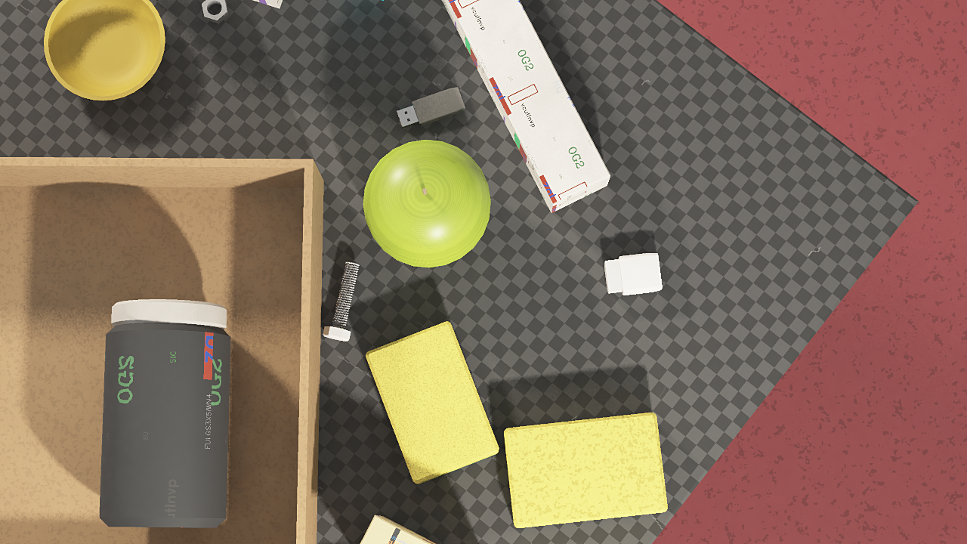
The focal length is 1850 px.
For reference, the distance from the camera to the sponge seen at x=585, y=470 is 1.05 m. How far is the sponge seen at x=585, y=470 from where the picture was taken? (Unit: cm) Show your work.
Distance ≈ 105.0 cm, as given
No estimate is needed, so the answer is 105.0 cm.
